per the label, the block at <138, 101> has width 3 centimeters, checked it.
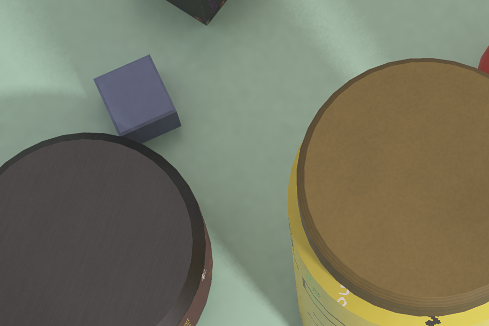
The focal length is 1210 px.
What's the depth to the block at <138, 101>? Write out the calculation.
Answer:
Actual size = 3.0 cm (your figure)
Edges: (109, 114), (165, 89)
Size in pixels = √((165 - 109)² + (114 - 89)²) = 61 px
Distance = focal length × actual size / size in pixels = 1210 × 3.0 / 61 = 59.5 cm
